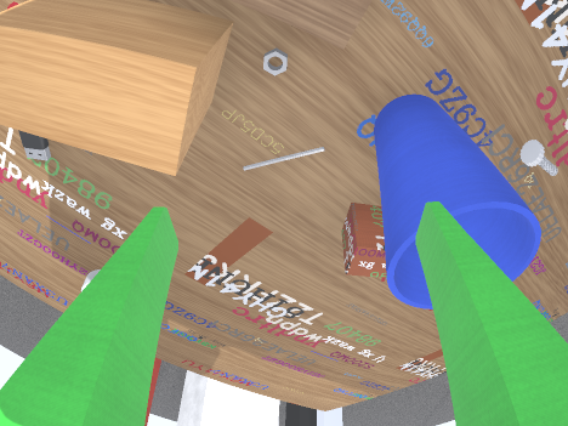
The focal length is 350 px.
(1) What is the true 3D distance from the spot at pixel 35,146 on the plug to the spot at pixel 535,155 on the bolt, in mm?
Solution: Roughly 366 millimeters
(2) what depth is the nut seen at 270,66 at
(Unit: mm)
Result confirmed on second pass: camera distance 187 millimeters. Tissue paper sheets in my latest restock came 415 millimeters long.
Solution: 187 millimeters
